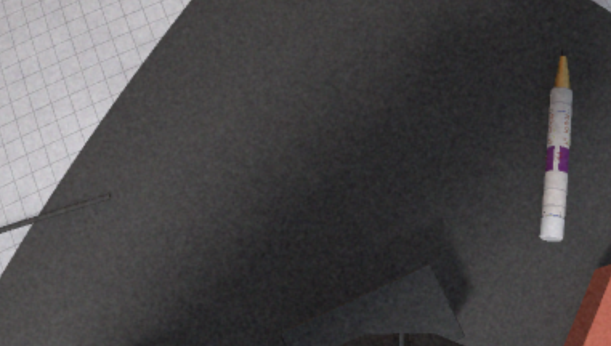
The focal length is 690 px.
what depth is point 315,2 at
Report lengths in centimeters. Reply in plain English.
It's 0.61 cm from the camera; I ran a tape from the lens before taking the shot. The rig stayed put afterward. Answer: It looks closer to 43 cm, so I'd double-check that 0.61 cm.
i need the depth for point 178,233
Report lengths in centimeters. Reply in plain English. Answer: That's 38.7 cm.
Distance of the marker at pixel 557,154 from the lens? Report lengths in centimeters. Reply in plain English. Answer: 39.5 cm, roughly.
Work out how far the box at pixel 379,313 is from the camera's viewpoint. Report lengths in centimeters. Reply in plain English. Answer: 32.9 cm.
